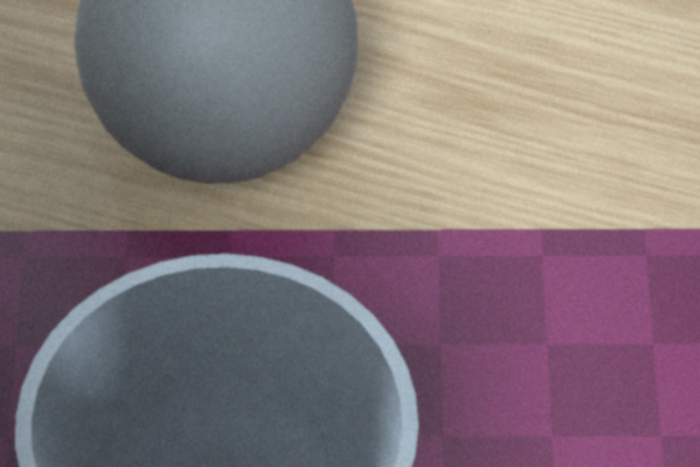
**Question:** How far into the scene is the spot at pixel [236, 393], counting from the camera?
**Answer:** 517 mm.

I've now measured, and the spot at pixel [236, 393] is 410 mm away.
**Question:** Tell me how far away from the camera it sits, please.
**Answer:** 410 mm.

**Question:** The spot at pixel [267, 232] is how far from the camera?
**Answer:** 474 mm.

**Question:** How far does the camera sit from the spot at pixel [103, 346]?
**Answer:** 389 mm.

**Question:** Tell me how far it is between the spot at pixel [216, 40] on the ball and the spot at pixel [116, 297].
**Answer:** 73 mm.

